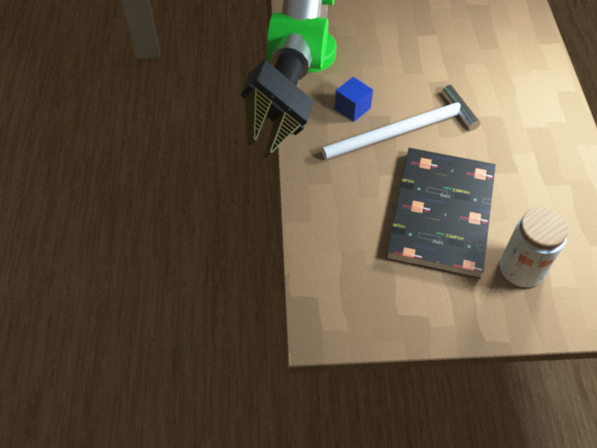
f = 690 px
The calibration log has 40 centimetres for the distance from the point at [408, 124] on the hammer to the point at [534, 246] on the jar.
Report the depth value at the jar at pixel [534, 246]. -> 111.9 centimetres.
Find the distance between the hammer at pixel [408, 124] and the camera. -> 139.8 centimetres.
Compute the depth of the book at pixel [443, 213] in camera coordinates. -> 127.7 centimetres.
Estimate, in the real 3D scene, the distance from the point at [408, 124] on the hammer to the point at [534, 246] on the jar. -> 40 centimetres.
